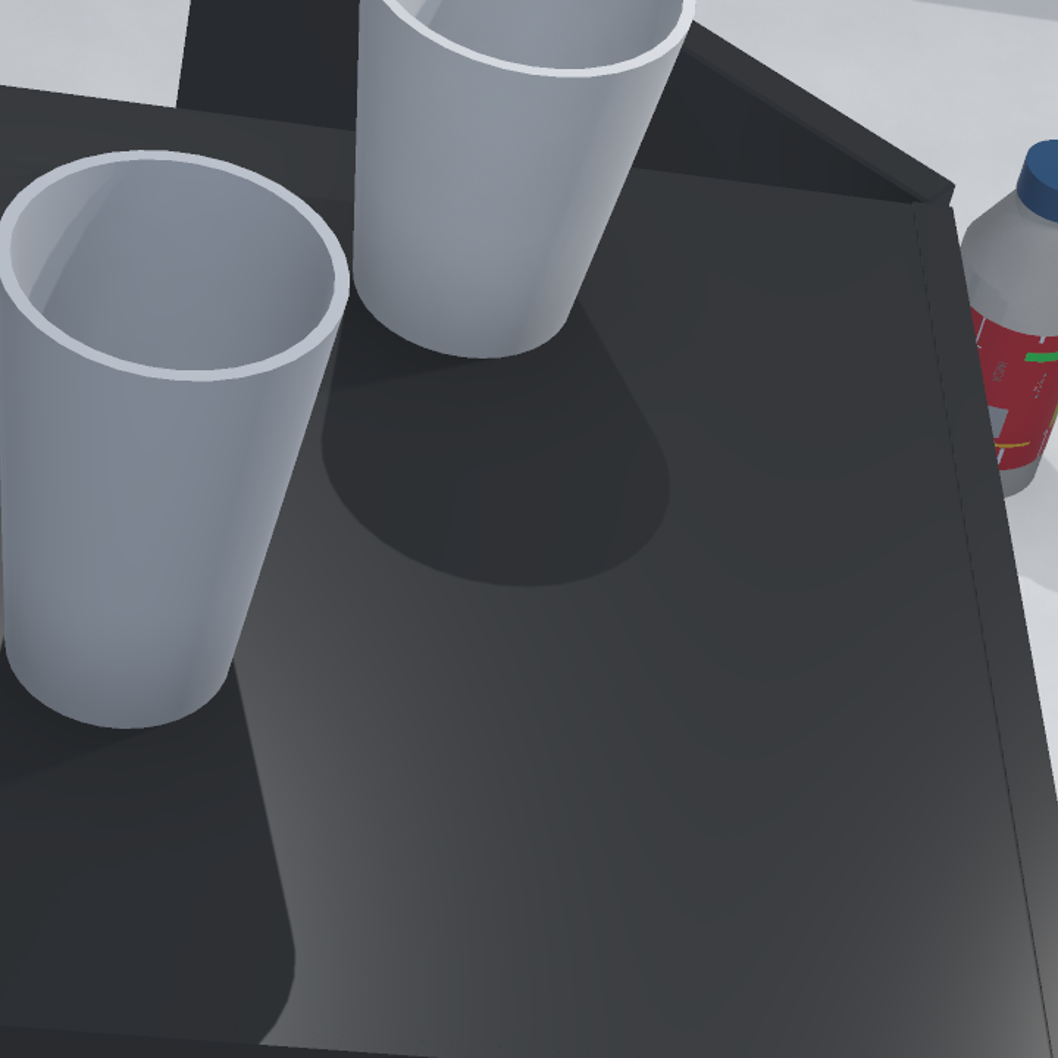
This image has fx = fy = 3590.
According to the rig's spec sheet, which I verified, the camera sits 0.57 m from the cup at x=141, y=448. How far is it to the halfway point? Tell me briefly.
Going by the figure you gave, it's 0.285 m.

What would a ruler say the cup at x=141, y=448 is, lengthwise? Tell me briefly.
It's 0.1 m long.

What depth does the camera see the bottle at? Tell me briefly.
It's 1.006 m away.

